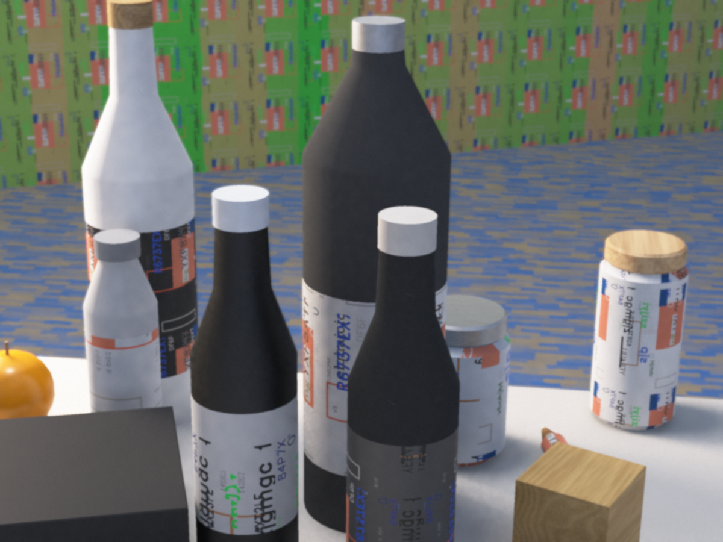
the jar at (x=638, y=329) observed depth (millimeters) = 927
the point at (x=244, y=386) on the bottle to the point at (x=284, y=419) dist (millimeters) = 34
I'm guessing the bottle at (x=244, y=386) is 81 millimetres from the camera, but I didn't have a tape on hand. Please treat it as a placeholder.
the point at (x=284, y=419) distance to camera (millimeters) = 731
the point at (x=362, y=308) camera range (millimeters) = 768
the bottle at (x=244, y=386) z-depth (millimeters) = 712
